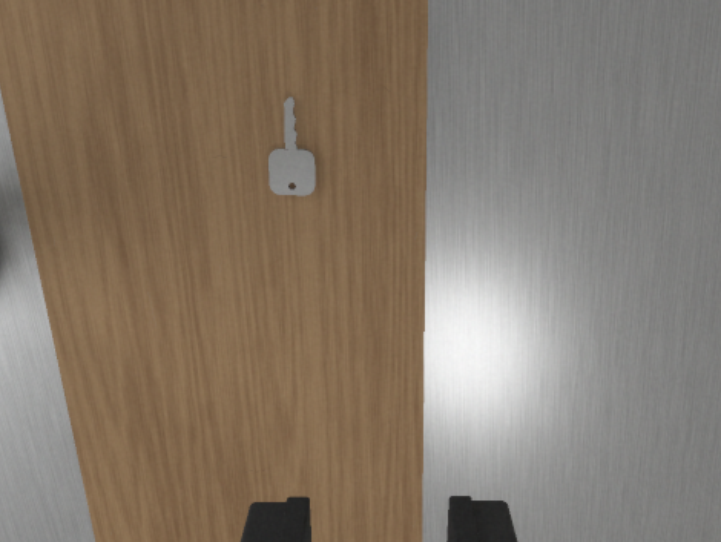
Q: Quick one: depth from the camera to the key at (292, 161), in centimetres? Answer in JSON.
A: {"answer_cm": 38.2}
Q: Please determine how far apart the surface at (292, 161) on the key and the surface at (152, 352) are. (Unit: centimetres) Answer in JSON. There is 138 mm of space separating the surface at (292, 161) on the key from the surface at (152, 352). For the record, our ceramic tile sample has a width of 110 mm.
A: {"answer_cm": 13.8}
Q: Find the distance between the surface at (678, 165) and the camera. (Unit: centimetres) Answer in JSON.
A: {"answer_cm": 35.5}
